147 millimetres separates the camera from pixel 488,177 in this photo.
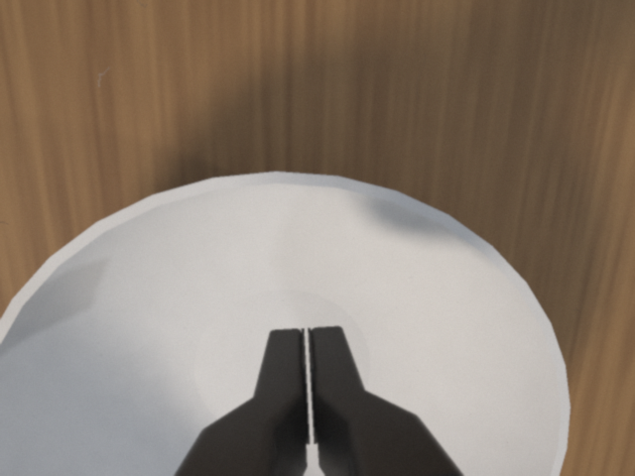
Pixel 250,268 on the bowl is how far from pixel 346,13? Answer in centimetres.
roughly 8 cm
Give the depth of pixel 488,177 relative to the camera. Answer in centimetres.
14.7 cm
